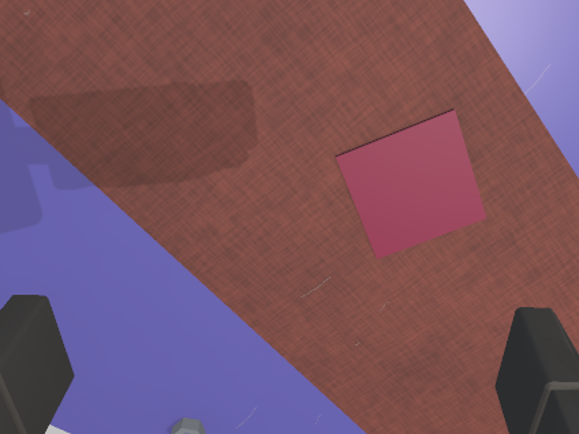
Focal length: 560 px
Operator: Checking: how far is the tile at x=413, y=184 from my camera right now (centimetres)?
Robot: Maybe 30.2 cm.
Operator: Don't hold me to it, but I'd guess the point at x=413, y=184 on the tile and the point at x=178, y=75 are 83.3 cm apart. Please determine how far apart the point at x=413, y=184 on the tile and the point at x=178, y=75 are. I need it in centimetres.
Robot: It's about 13.5 cm.
